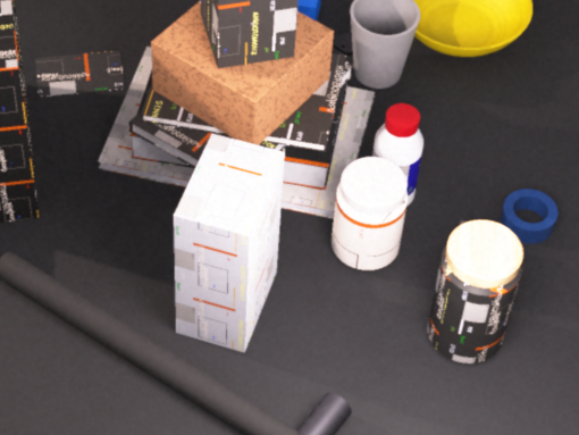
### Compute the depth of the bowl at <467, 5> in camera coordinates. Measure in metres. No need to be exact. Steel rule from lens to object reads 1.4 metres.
1.4 metres.

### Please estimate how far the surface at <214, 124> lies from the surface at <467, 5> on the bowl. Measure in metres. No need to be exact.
0.3 metres.

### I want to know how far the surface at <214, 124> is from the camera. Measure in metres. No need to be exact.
1.2 metres.

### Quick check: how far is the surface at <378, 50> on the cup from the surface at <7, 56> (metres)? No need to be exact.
0.3 metres.

